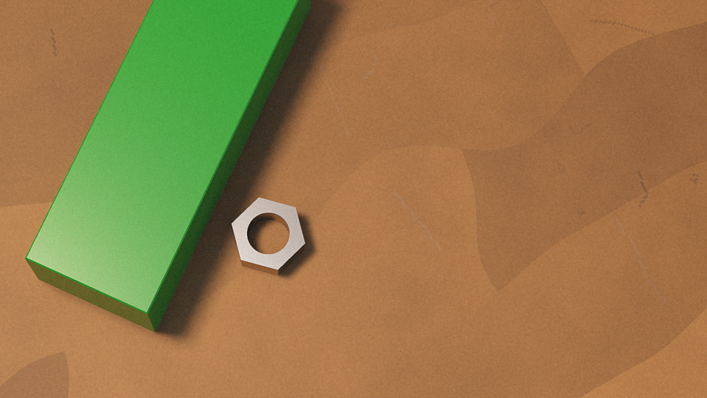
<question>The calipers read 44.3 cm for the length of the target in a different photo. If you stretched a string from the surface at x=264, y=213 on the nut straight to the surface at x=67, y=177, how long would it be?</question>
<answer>about 6 cm</answer>
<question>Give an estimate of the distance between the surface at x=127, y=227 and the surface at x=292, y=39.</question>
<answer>about 8.2 cm</answer>
